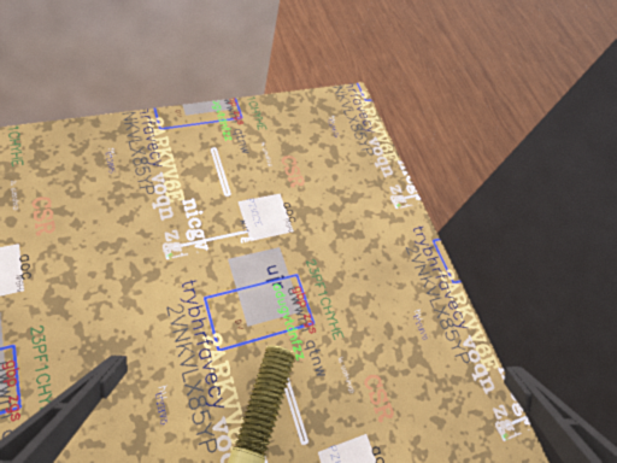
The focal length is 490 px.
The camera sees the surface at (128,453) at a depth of 28 centimeters.
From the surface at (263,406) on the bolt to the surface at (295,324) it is 7 centimeters.
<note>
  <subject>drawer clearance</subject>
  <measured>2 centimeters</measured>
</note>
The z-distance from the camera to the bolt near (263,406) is 28 centimeters.
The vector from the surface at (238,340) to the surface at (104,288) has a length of 9 centimeters.
